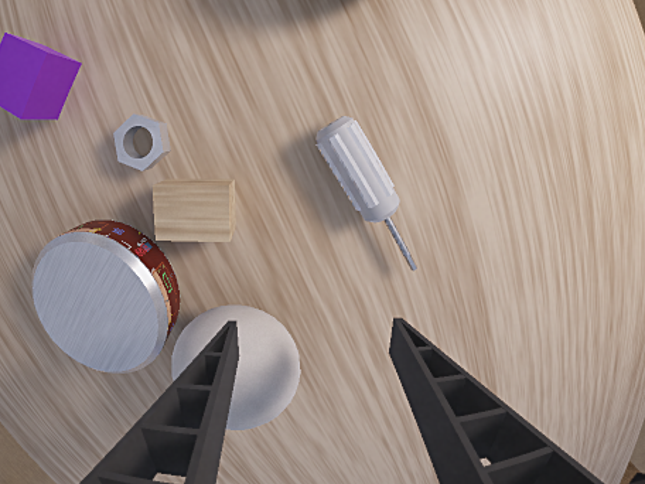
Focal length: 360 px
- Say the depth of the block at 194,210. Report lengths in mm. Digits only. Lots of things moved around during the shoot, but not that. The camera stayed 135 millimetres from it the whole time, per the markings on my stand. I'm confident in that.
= 135
